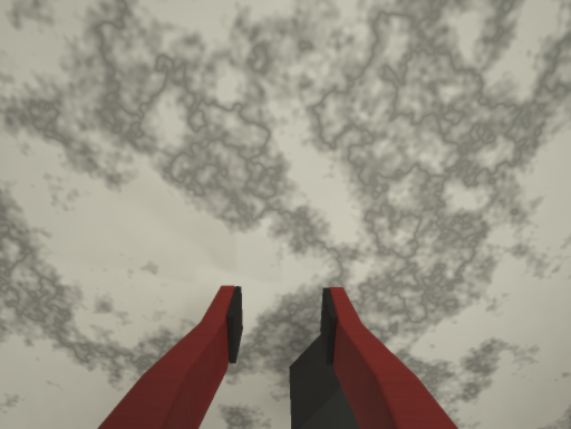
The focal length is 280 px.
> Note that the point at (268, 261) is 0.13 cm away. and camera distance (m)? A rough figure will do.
About 0.13 metres, going by the photo. Is 0.13 cm a typo?
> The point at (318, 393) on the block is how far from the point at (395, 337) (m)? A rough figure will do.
approx. 0.05 metres
